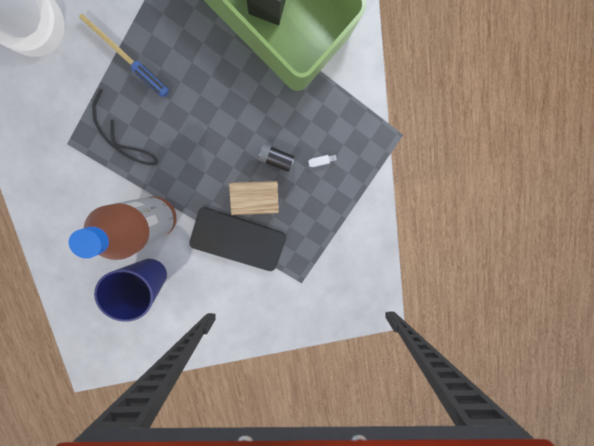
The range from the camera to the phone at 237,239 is 437 mm.
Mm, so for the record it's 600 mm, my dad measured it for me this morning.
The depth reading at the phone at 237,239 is 600 mm.
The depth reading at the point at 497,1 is 1611 mm.
